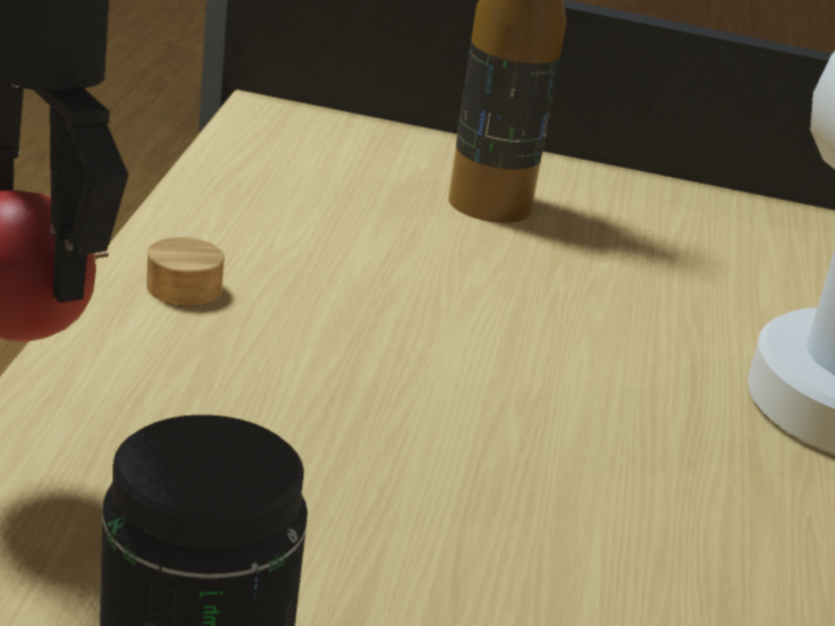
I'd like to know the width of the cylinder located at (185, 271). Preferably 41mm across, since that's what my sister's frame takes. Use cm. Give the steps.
Distance from the camera ~ 91.2 cm
Edge pixels: (146, 271), (222, 271)
Span in the image = 222 - 146 = 76 px
Focal length ~ 1580 px
Physical span = distance from the camera * span in the image / focal length = 91.2 * 76 / 1580 = 4.4 cm
